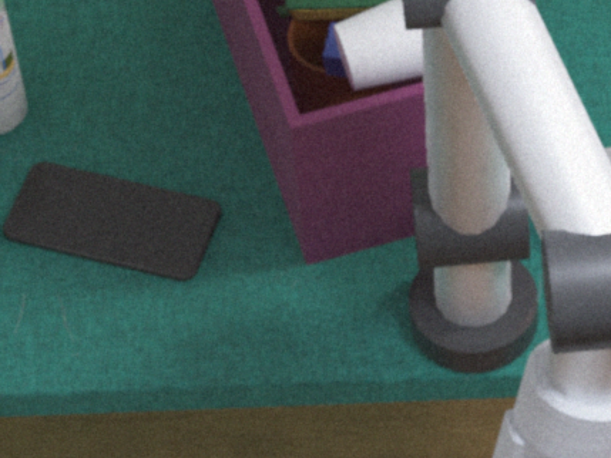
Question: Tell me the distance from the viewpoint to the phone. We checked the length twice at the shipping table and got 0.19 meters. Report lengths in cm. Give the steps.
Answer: Actual size = 19.0 cm (your figure)
Edge pixels: (15, 198), (208, 243)
Size in the image = sqrt((208 - 15)**2 + (243 - 198)**2) = 198 px
Focal length ~ 2960 px
Depth = focal length * actual size / size in the image = 2960 * 19.0 / 198 = 284.0 cm
